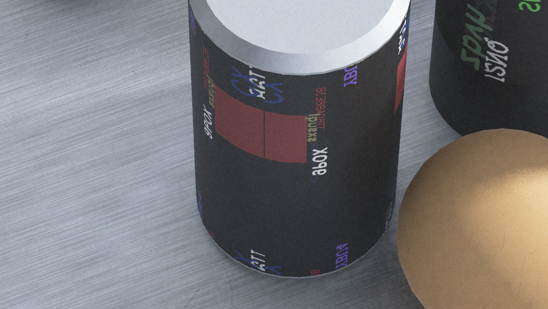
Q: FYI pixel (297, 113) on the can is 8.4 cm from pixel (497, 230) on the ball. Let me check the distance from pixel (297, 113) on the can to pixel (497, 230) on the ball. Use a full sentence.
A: The direct distance between pixel (297, 113) on the can and pixel (497, 230) on the ball works out to 8.4 cm.
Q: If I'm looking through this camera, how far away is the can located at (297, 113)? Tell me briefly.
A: The depth of the can located at (297, 113) is 84.7 cm.
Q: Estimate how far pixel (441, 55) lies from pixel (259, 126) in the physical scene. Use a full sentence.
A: The direct distance between pixel (259, 126) and pixel (441, 55) works out to 12.4 cm.
